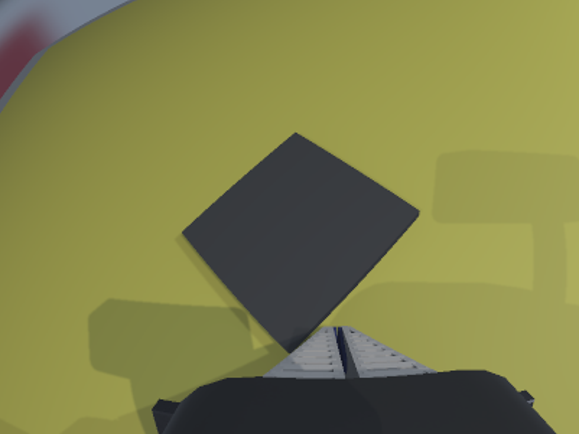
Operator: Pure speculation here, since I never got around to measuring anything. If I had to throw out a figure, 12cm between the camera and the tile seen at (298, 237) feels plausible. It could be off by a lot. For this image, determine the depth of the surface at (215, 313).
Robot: 15.4cm
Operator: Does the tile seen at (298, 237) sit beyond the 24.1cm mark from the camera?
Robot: nope
